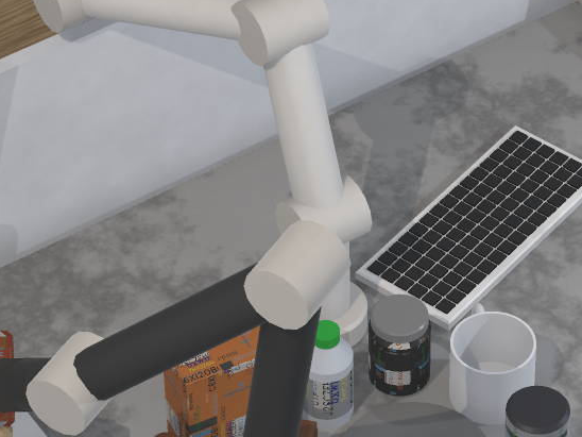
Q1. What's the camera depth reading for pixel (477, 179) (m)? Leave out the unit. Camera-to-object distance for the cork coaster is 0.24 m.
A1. 3.75

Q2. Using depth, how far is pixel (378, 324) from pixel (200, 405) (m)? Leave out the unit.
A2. 0.23

